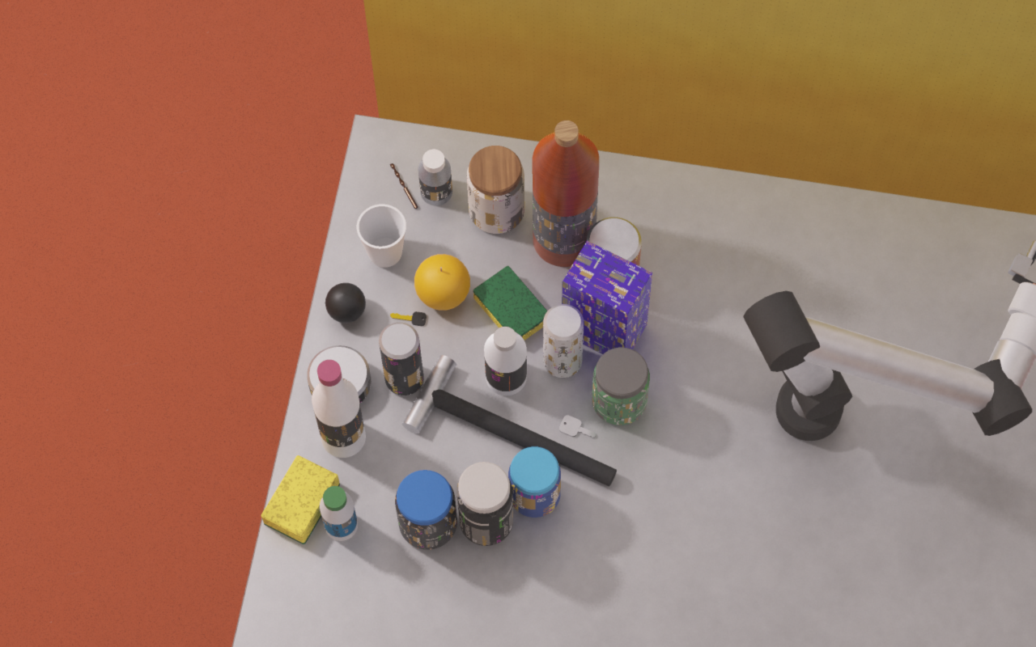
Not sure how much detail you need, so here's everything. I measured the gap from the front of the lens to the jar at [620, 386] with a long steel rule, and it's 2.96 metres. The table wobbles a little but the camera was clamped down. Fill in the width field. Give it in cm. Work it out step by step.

Distance from the camera = 296.0 cm (given)
Edge pixels: (592, 384), (648, 388)
Size in pixels = √((648 − 592)² + (388 − 384)²) = 56 px
Focal length ≈ 2260 px
Real size = distance from the camera × size in pixels / focal length = 296.0 × 56 / 2260 = 7.3 cm
